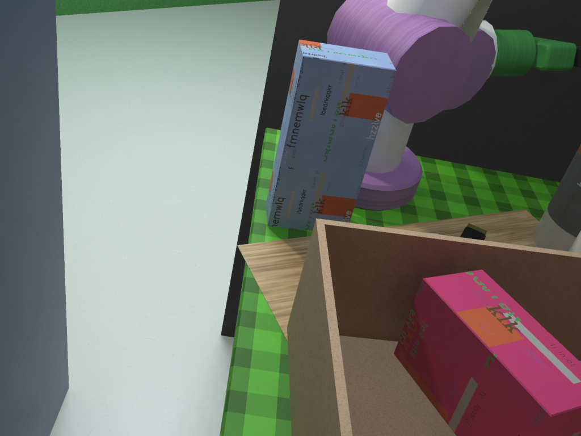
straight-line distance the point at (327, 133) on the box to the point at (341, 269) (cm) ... 15.4
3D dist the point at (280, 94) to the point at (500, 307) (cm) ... 65.9
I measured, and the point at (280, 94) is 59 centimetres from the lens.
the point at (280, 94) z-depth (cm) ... 59
